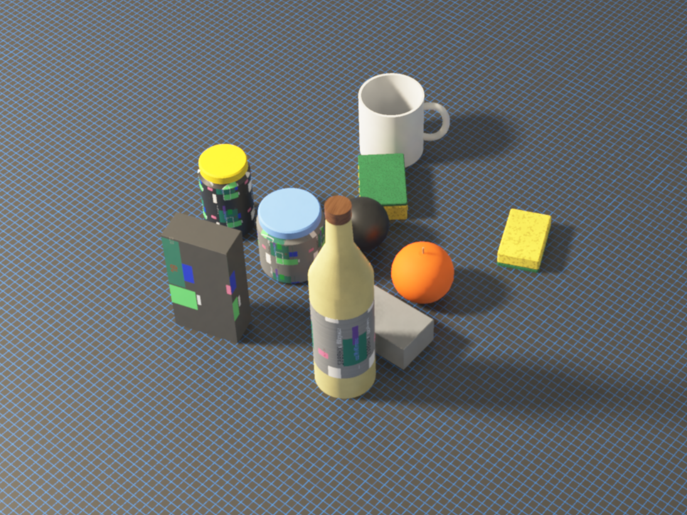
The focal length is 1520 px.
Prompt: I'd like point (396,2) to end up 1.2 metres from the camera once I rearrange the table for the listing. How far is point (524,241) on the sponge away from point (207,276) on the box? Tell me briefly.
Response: From point (524,241) on the sponge to point (207,276) on the box it is 0.43 metres.

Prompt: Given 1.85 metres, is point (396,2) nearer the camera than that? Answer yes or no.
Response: no

